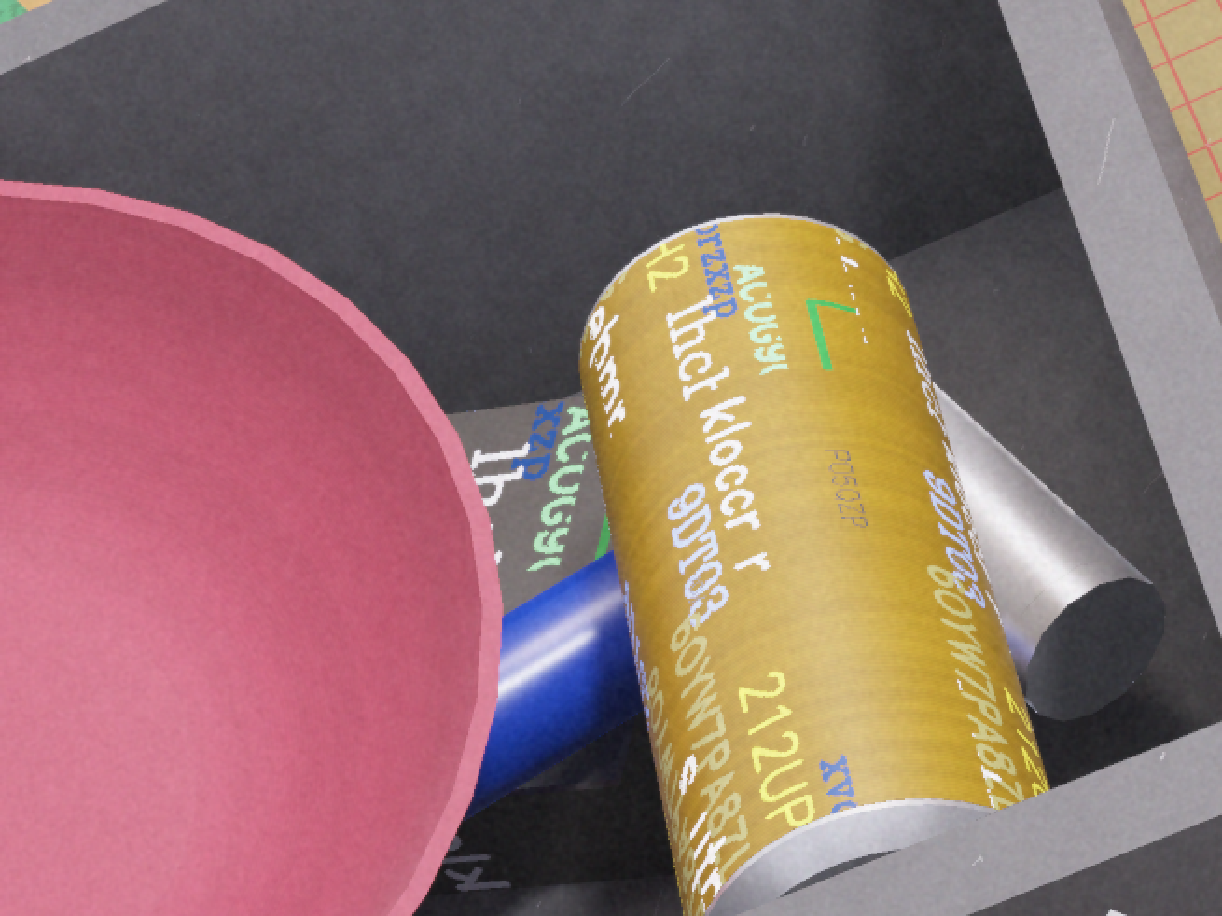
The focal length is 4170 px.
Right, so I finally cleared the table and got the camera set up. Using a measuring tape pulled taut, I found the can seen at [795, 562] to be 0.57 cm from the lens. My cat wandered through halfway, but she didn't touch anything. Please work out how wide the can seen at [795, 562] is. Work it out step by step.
0.57 cm can't be right, so I'll go by the picture.
Distance ≈ 60.6 cm
Endpoints: (624, 599), (964, 501)
Size in pixels = √((964 − 624)² + (599 − 501)²) = 354 px
Actual size = distance × size in pixels / focal length = 60.6 × 354 / 4170 = 5.1 cm
